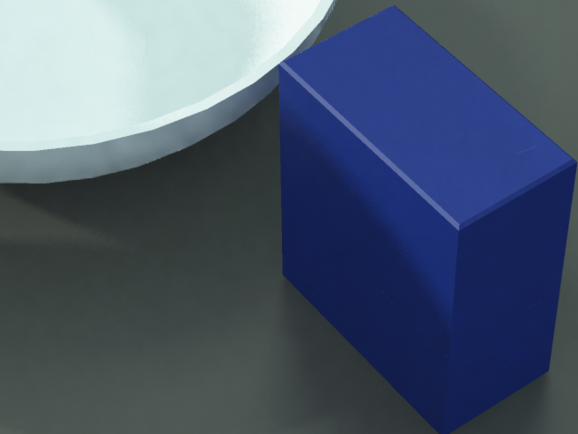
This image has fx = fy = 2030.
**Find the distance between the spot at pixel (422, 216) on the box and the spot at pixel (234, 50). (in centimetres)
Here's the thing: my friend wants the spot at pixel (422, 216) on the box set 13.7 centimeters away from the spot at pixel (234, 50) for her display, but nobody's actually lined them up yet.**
13.6 centimetres

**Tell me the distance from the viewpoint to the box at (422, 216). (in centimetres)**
42.7 centimetres

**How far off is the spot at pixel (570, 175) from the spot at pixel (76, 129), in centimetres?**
15.5 centimetres

